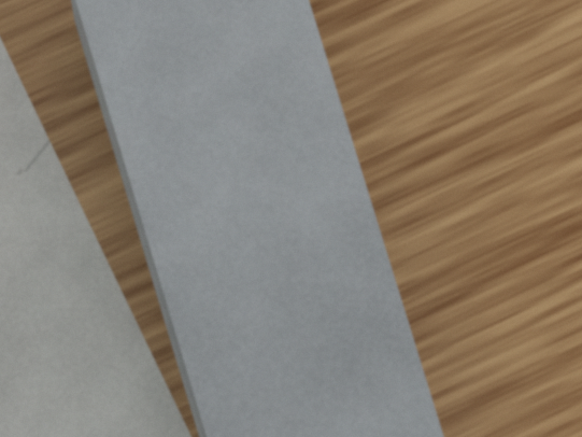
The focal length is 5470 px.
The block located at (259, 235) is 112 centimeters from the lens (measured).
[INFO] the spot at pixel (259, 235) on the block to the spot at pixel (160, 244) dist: 2 centimeters
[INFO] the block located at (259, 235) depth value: 112 centimeters
